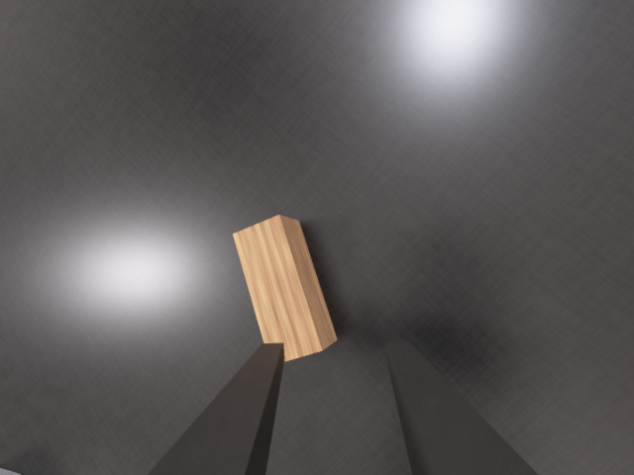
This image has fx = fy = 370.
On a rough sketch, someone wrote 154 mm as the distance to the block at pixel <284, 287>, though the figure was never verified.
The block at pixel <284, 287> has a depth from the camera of 164 mm.
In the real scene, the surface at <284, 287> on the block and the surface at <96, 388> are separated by 150 mm, point to point.
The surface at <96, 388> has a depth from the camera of 224 mm.
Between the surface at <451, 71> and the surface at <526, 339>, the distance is 123 mm.
